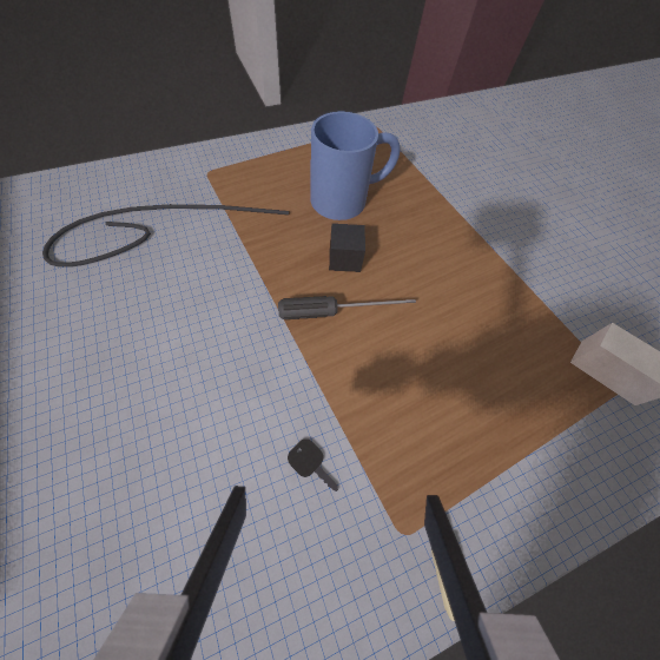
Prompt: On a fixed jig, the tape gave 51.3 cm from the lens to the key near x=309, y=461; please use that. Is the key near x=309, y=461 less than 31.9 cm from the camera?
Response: No.

